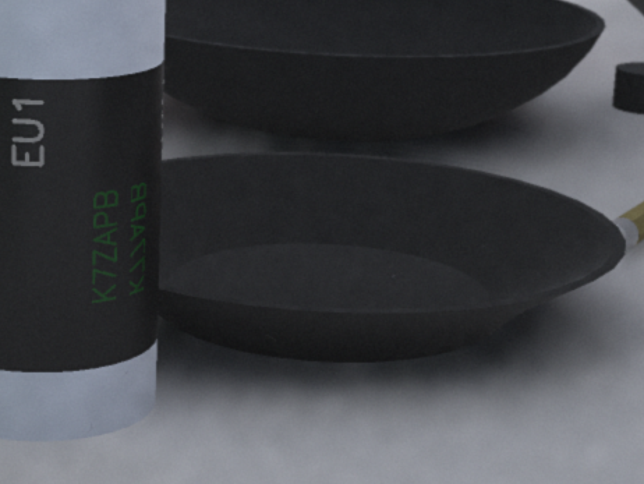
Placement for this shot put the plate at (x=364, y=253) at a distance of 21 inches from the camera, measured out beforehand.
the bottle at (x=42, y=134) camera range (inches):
15.1
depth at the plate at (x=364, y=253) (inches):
21
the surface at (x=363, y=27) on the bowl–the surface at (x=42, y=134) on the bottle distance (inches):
16.4
